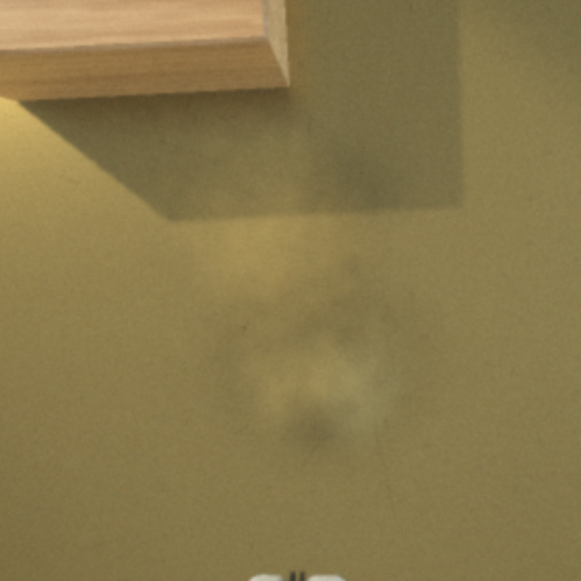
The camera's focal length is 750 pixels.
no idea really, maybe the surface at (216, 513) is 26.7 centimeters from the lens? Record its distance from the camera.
19.8 centimeters
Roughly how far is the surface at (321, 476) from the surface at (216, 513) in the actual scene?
3 centimeters
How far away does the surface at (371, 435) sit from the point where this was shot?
19.3 centimeters
